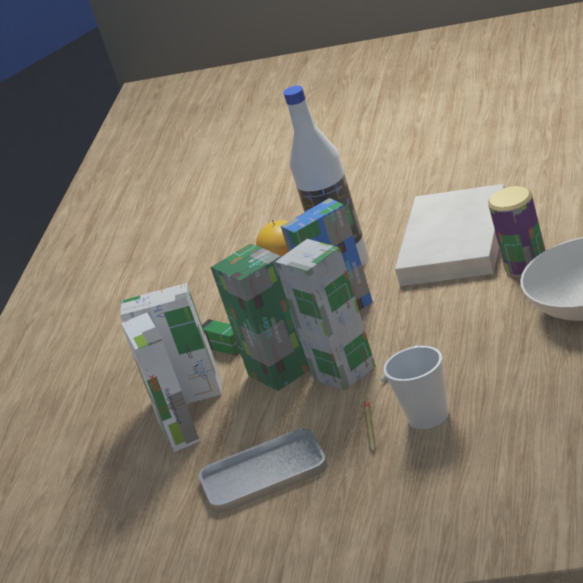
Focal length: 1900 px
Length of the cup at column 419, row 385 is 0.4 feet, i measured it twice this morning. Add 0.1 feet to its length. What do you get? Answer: That comes to 0.5 feet.
